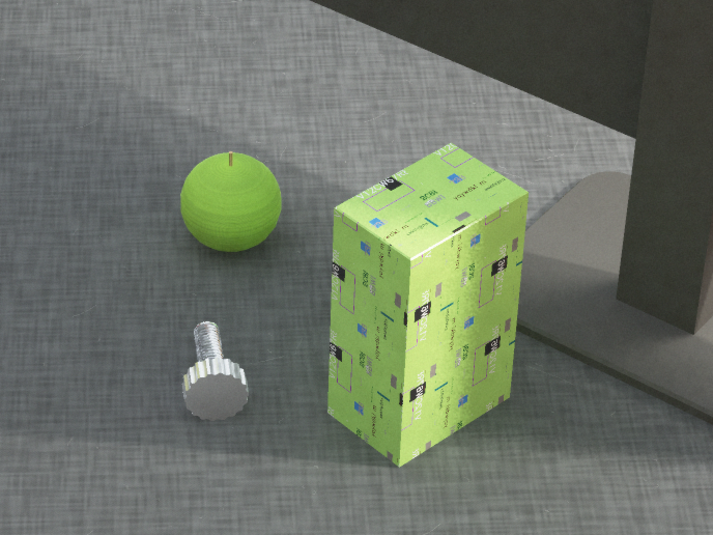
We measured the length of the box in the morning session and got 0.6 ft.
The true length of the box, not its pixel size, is 0.6 ft.
